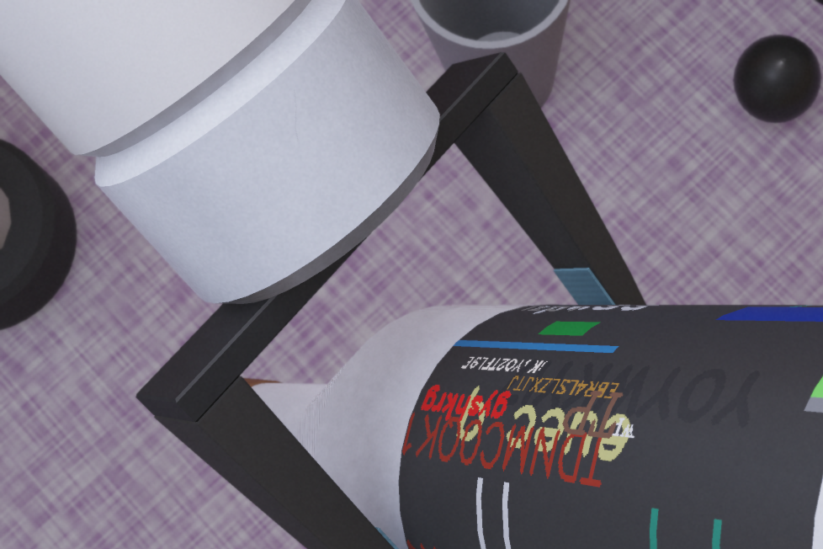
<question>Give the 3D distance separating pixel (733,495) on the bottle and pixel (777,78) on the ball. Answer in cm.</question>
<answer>42.1 cm.</answer>
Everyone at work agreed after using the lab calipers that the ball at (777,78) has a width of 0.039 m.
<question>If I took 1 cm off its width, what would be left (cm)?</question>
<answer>2.9 cm.</answer>
